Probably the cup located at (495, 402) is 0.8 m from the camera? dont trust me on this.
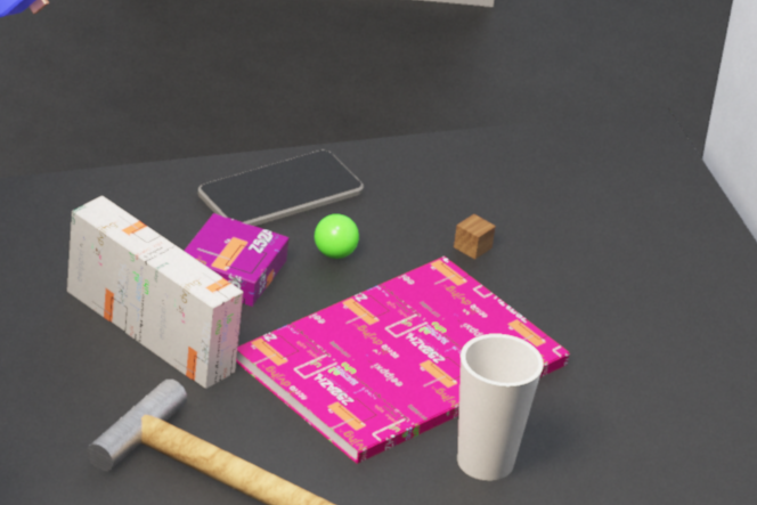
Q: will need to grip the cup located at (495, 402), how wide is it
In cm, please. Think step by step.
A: Depth ≈ 290.6 cm
Opposite edges: (459, 405), (529, 408)
Apparent size = √((529 − 459)² + (408 − 405)²) = 70 px
Focal length ≈ 3500 px
Real size = depth × apparent size / focal length = 290.6 × 70 / 3500 = 5.8 cm
